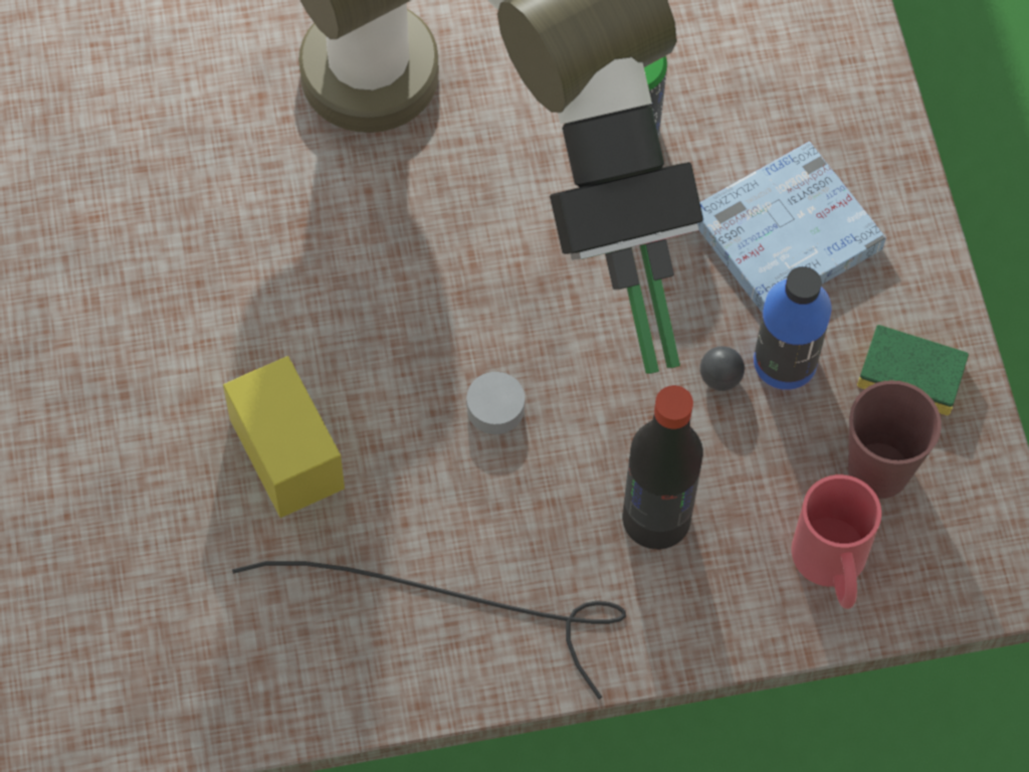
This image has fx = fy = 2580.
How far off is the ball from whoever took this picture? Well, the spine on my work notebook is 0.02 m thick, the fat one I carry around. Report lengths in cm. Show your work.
Real size ≈ 3.9 cm
Opposite edges: (699, 368), (744, 368)
Apparent size = 744 - 699 = 45 px
Depth = focal length · real size / apparent size = 2580 · 3.9 / 45 = 223.6 cm
